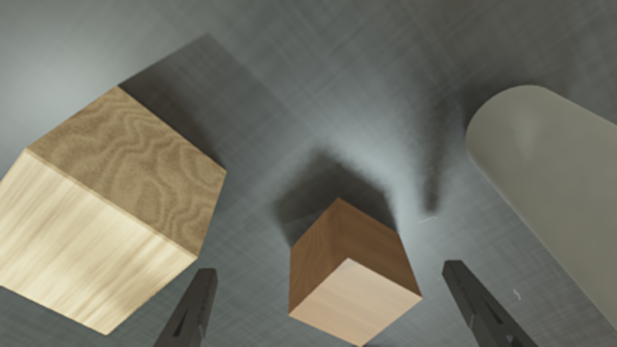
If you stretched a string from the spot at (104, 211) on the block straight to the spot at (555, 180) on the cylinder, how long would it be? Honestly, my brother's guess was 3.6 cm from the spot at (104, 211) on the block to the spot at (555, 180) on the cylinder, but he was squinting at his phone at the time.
9.5 cm
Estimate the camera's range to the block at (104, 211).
7.5 cm
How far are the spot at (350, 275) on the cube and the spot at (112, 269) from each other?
6.1 cm
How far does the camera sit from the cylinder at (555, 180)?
7.5 cm
